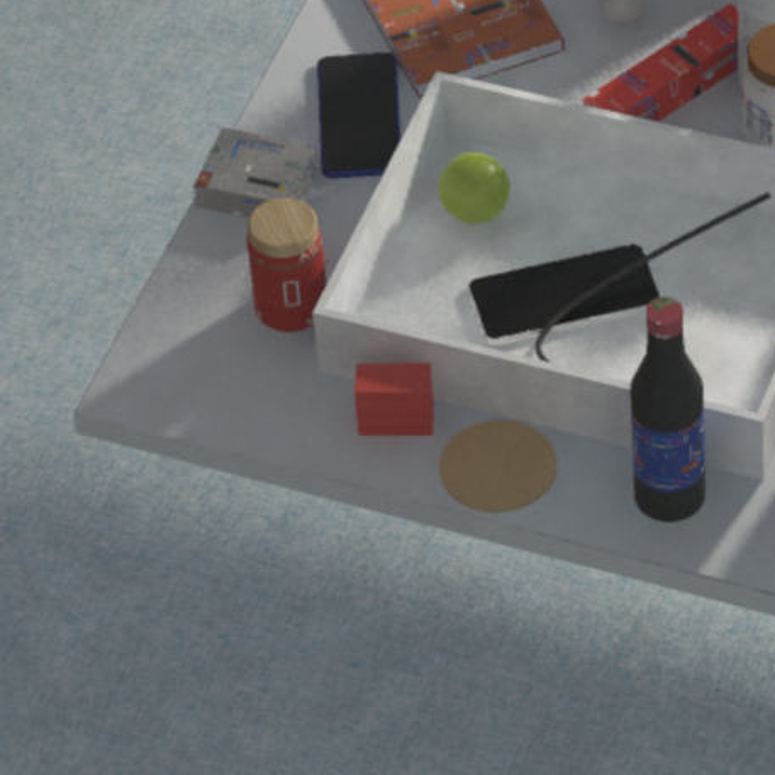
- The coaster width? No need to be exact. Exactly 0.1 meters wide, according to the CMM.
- 0.1 meters
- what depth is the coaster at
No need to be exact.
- 4.3 meters
